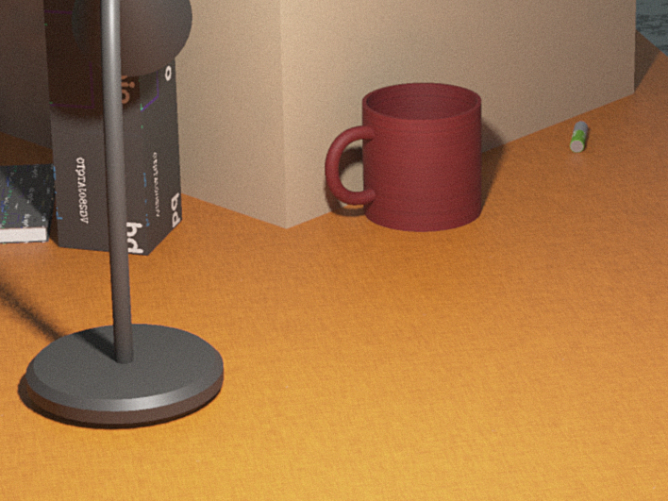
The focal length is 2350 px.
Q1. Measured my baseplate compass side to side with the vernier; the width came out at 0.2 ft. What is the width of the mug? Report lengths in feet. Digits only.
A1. 0.4

